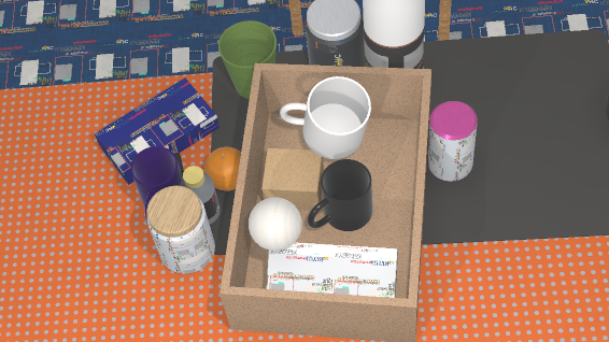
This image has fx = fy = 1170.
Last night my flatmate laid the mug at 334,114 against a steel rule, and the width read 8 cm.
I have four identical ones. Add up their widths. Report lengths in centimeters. 32
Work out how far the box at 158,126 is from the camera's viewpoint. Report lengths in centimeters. 130
